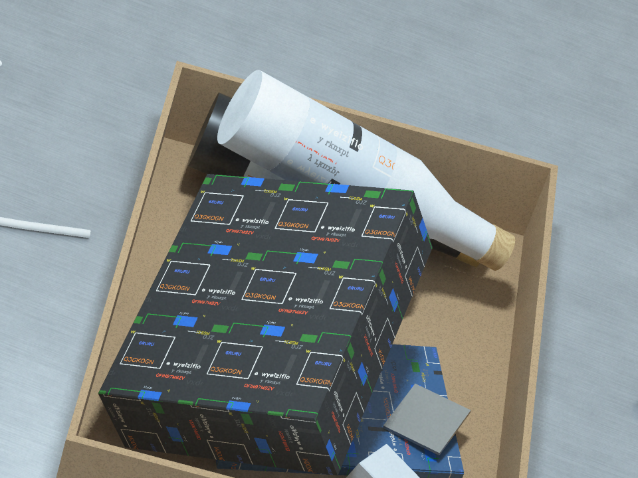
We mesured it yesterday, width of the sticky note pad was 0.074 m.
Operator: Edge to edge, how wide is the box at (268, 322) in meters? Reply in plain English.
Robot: The true width of the box at (268, 322) is 0.17 m.
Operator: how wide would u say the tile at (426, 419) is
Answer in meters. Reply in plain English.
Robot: The physical width of the tile at (426, 419) comes out to 0.04 m.
